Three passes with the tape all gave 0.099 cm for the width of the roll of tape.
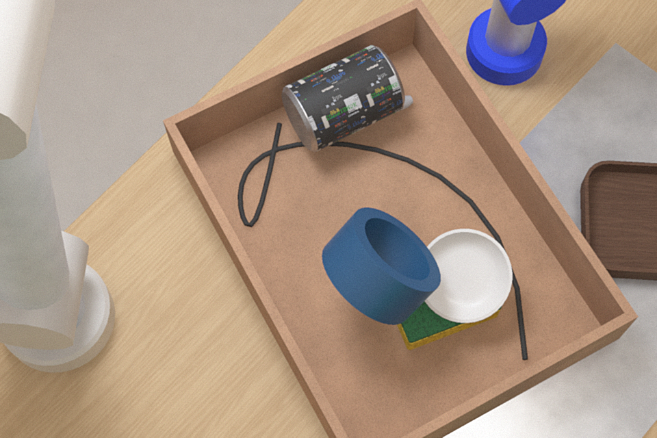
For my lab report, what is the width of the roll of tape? It looks closer to 0.099 m, so I'd double-check that 0.099 cm.
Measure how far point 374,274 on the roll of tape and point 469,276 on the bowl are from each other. I get 0.136 m.
